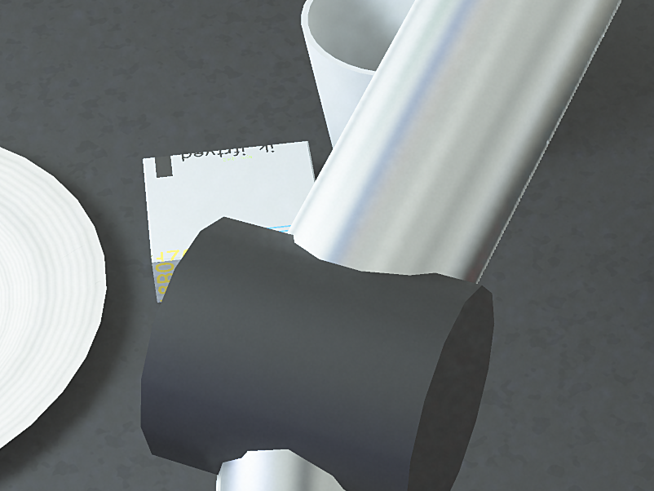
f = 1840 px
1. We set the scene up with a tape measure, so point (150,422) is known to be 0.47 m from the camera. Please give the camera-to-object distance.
0.47 m
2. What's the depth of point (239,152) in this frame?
1.011 m
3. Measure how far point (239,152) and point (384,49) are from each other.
0.109 m
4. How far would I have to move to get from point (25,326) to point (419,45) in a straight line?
0.499 m
